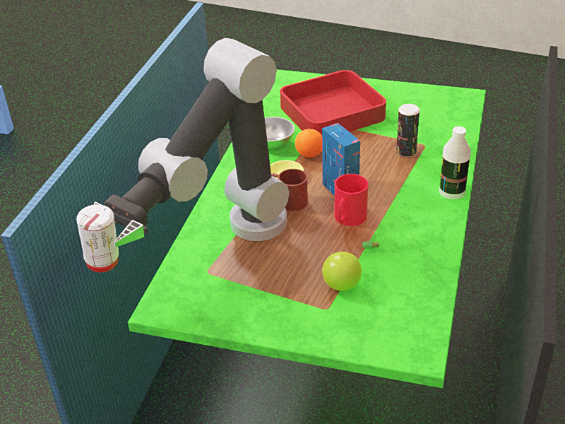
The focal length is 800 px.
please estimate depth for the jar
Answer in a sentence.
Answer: Along the camera's viewing axis, the jar is 1.51 meters out.
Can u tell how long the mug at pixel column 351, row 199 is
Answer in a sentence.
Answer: The span of the mug at pixel column 351, row 199 along its longest direction is 0.12 meters.
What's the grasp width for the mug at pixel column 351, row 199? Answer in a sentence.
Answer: Width-wise, the mug at pixel column 351, row 199 comes in at 0.07 meters.
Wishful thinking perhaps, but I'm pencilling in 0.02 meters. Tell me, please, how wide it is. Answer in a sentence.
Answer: The true width of the mug at pixel column 351, row 199 is 0.07 meters.
